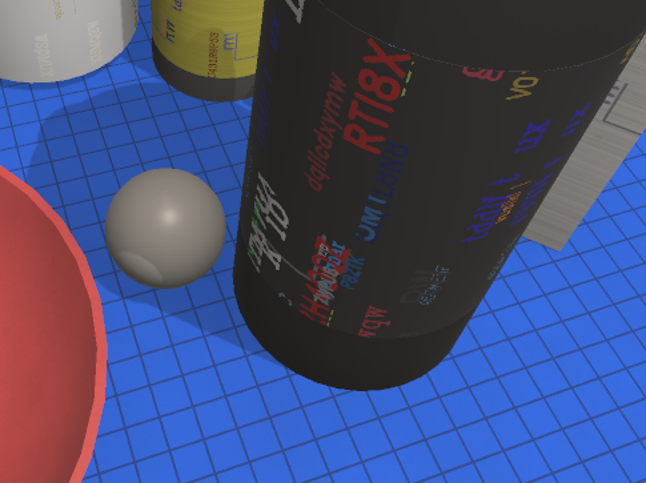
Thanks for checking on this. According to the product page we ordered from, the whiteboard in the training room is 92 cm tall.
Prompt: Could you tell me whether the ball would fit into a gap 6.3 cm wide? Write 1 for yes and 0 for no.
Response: 1

